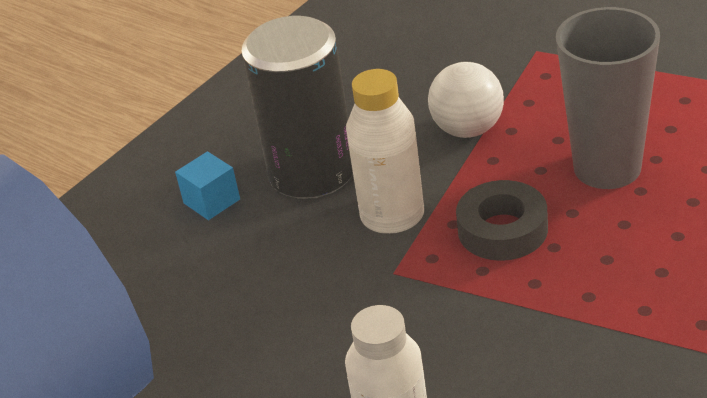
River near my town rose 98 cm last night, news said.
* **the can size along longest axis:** 13.3 cm
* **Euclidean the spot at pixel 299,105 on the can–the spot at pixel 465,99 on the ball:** 13.1 cm
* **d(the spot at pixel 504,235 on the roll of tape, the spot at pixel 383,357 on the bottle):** 18.7 cm
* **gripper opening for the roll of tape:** 6.2 cm
